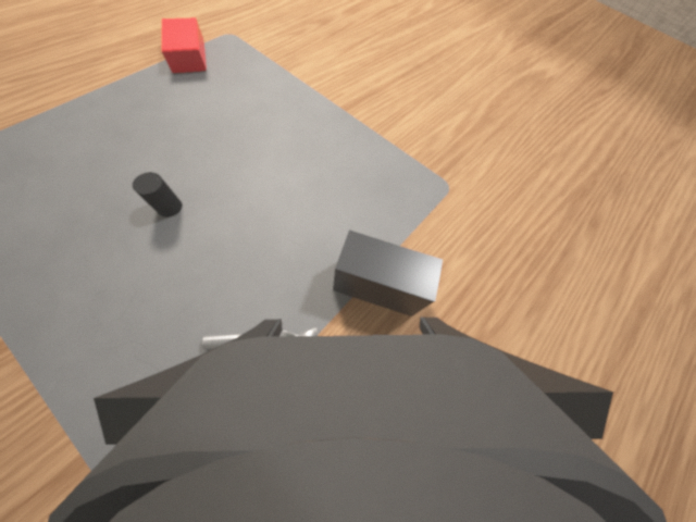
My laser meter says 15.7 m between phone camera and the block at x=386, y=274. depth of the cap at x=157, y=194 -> About 18.6 cm.
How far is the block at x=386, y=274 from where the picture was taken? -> It looks closer to 15.7 cm, so I'd double-check that 15.7 m.
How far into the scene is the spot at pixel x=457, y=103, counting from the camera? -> About 29.7 cm.
